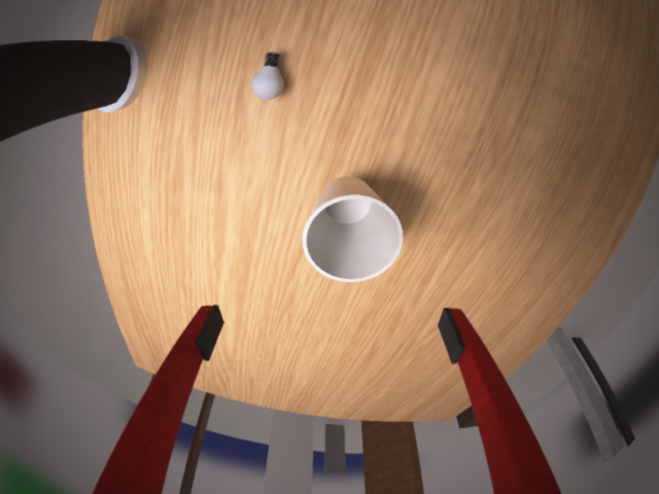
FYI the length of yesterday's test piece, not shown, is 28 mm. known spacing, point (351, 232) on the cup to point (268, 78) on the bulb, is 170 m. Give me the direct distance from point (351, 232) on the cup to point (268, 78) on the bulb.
170 m can't be right. It looks like about 173 mm.
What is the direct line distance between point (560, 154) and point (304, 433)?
I'd say 1775 mm.
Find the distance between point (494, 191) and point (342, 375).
Straight line: 405 mm.
